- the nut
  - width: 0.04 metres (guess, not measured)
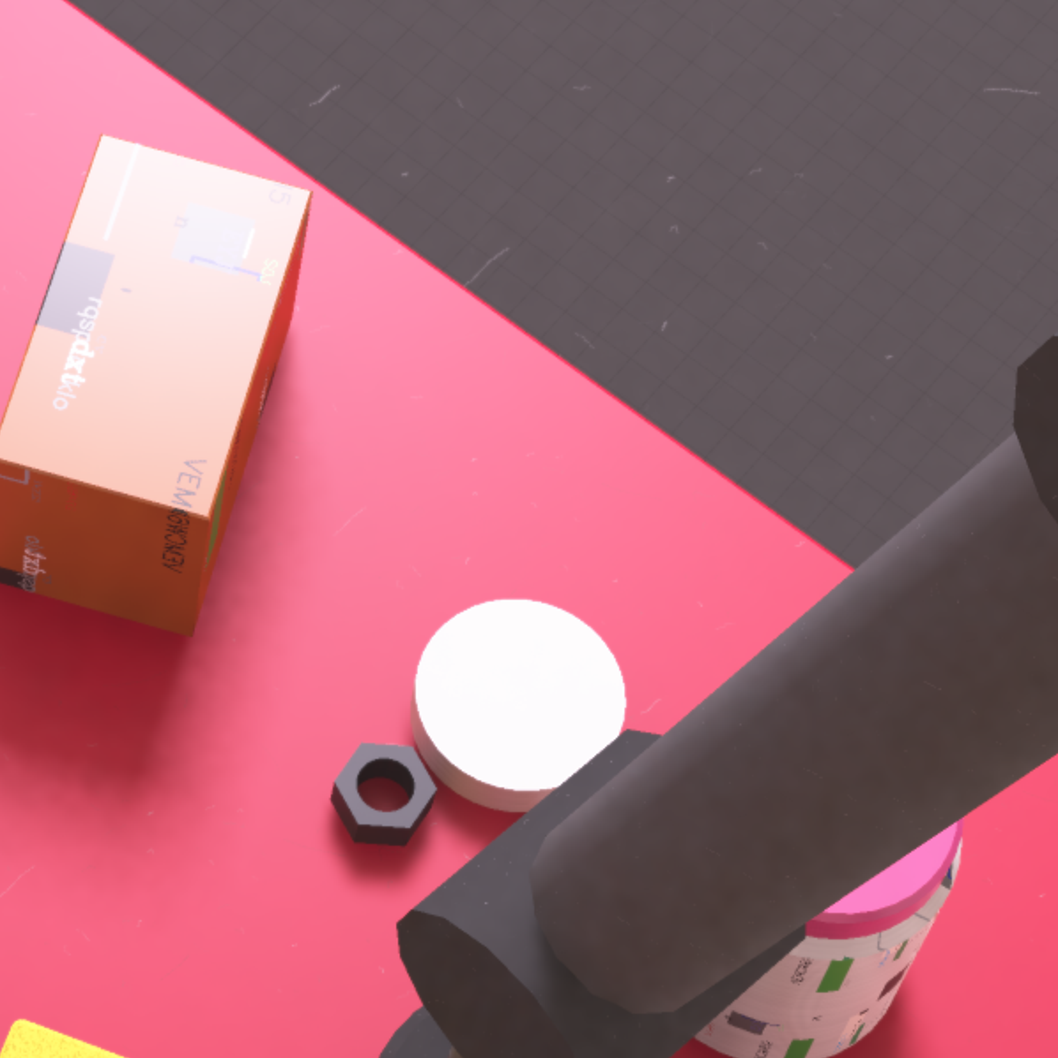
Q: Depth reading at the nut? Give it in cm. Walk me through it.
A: Real size ~ 2.8 cm
Edges: (333, 790), (432, 798)
Size in the image = sqrt((432 - 333)**2 + (798 - 790)**2) = 99 px
Focal length ~ 4560 px
Distance = focal length * real size / size in the image = 4560 * 2.8 / 99 = 129.0 cm
